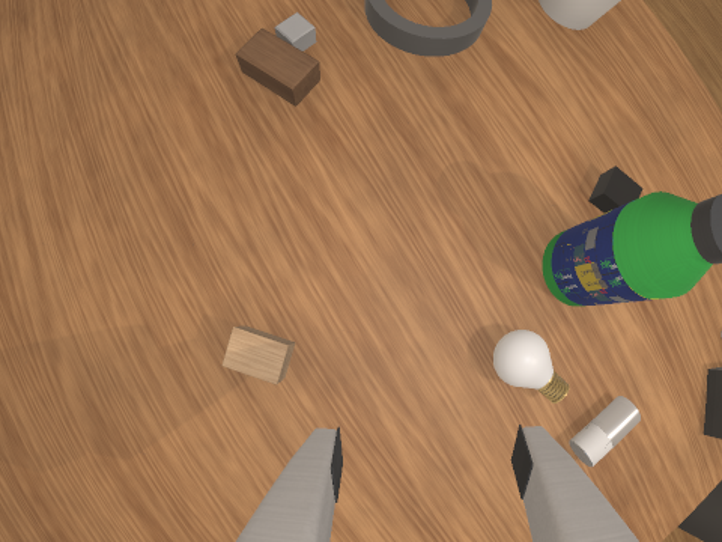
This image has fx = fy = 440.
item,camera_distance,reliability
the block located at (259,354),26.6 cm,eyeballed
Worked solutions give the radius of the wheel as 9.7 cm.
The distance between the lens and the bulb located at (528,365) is 24.2 cm.
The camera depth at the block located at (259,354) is 23.8 cm.
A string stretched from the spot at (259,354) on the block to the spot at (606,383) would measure 24.2 cm.
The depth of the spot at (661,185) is 29.9 cm.
